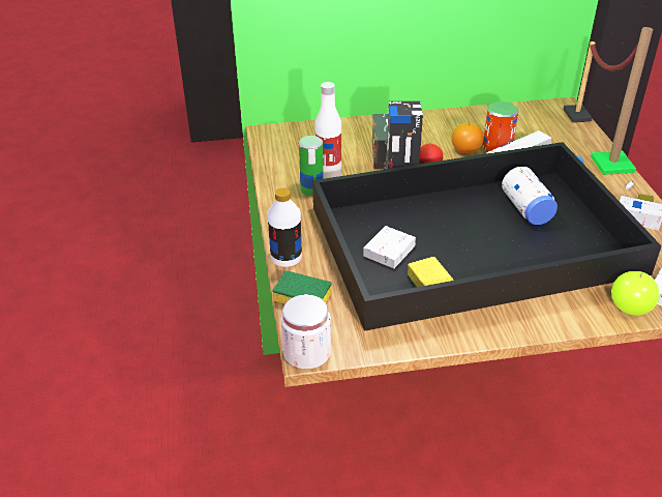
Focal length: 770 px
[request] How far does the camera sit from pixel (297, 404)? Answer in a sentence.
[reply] Seen from the camera, pixel (297, 404) lies at a depth of 2.4 m.
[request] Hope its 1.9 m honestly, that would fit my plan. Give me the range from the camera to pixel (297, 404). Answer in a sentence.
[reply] Along the camera's viewing axis, pixel (297, 404) is 2.4 m out.
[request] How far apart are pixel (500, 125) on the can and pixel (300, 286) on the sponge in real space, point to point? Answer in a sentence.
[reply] Pixel (500, 125) on the can and pixel (300, 286) on the sponge are 0.7 m apart.
